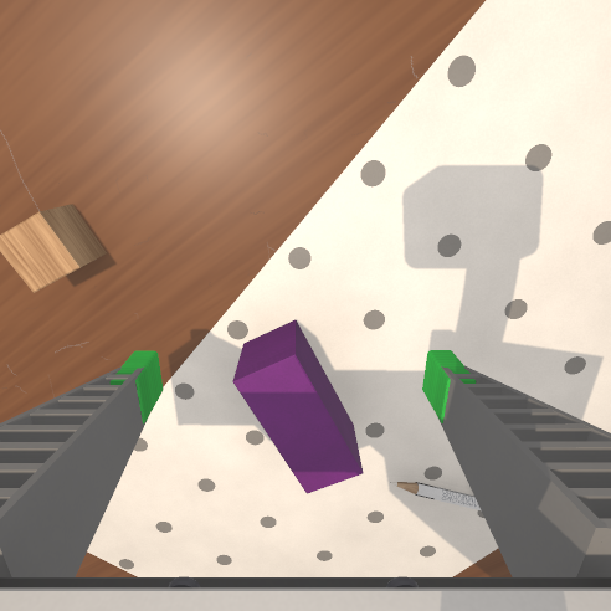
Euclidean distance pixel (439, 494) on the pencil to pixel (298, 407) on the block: 112 millimetres
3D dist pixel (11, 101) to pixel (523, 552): 212 millimetres
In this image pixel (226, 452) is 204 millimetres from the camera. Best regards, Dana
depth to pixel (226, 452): 204 millimetres
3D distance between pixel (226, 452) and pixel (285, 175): 143 millimetres
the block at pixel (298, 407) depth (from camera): 153 millimetres
